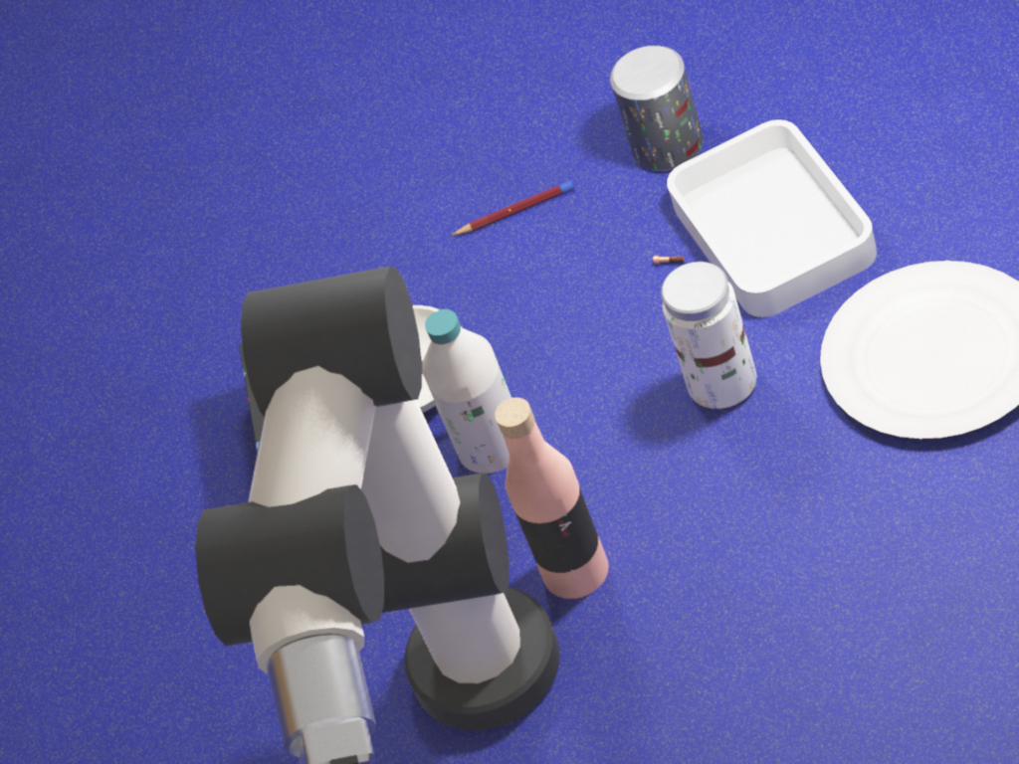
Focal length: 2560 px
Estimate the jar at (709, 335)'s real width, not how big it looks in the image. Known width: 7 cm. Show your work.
Physical size = 7.0 cm (your figure)
So the width is 7.0 cm.
